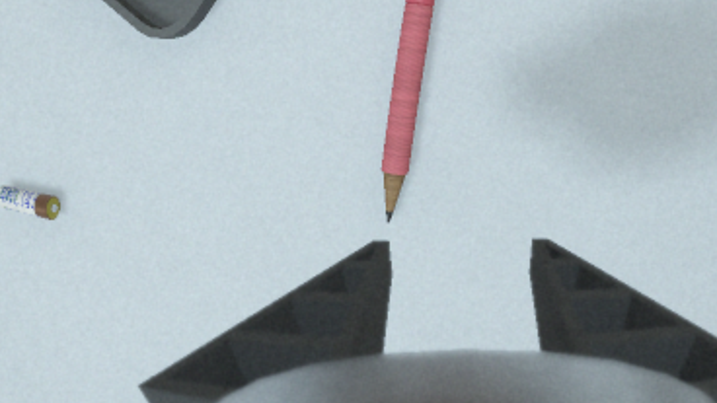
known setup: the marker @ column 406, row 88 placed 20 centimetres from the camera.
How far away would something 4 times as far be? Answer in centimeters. 80 centimetres
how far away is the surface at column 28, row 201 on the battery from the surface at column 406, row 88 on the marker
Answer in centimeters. 23.4 centimetres
